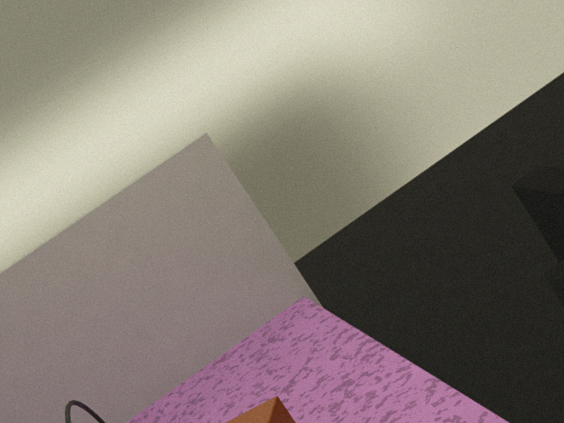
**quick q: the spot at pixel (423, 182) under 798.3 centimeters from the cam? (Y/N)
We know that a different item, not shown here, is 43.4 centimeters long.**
Y

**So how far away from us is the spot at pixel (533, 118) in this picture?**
roughly 507.7 centimeters

